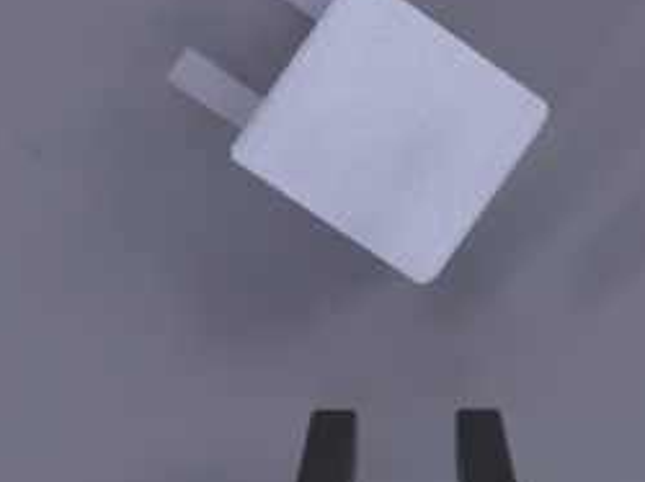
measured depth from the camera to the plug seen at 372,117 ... 135 millimeters
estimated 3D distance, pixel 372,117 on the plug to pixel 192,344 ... 59 millimeters
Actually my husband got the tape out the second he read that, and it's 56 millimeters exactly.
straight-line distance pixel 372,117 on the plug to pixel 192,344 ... 56 millimeters
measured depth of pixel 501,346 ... 158 millimeters
